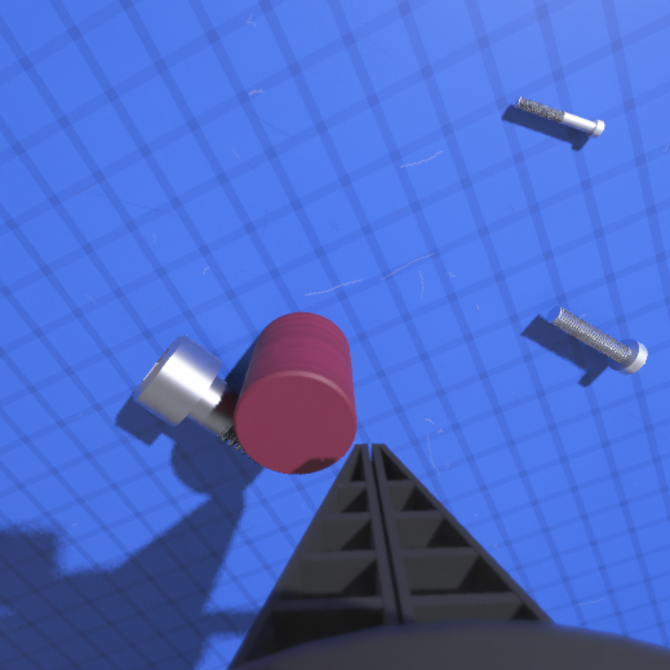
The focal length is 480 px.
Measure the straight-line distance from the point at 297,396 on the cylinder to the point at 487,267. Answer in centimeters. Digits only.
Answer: 7.3
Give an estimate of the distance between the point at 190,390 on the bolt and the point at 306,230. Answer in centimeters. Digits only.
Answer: 5.8
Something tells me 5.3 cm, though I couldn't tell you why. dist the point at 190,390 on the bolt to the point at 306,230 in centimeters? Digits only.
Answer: 5.8
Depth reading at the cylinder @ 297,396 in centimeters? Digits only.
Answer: 11.8
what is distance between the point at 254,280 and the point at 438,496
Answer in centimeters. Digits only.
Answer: 10.8
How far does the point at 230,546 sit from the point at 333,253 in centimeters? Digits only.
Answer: 12.7
